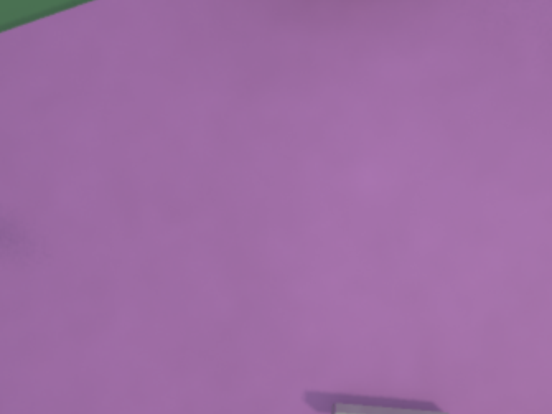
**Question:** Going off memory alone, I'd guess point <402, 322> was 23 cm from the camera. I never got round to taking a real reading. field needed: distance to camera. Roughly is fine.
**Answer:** 21 cm

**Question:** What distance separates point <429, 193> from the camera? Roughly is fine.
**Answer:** 20 cm

